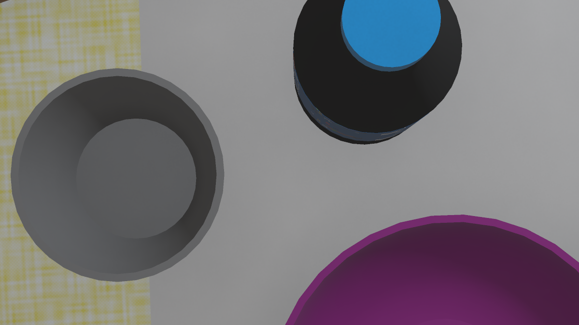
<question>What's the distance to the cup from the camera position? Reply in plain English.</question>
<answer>Relative to the camera, the cup sits at a depth of 30.3 inches.</answer>
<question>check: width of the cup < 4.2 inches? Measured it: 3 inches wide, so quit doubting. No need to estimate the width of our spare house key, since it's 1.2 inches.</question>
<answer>Yes</answer>
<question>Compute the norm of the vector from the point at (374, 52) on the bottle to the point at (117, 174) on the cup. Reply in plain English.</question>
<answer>In the real scene, the point at (374, 52) on the bottle and the point at (117, 174) on the cup are separated by 9.2 inches, point to point.</answer>
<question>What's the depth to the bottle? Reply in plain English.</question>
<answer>The range from the camera to the bottle is 19.9 inches.</answer>
